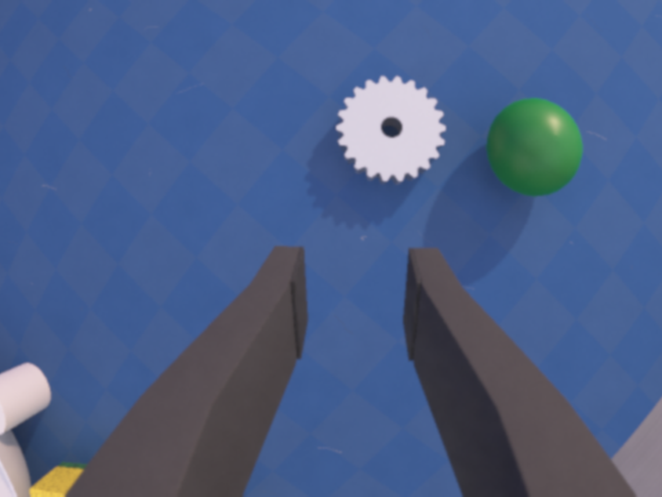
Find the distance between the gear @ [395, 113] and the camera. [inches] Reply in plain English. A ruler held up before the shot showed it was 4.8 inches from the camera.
From what you told me, 4.8 inches.

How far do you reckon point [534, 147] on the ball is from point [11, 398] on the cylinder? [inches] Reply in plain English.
8.3 inches

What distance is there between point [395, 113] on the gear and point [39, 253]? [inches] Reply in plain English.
It comes to 6.1 inches.

